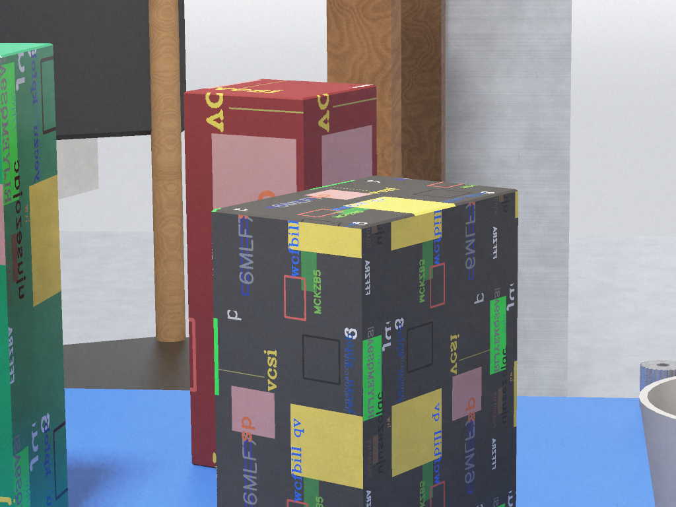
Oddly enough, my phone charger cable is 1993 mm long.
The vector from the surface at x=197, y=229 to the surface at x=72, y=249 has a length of 4089 mm.
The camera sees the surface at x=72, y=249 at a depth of 5008 mm.
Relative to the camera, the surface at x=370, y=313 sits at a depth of 718 mm.
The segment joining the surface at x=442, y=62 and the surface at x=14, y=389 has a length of 2375 mm.
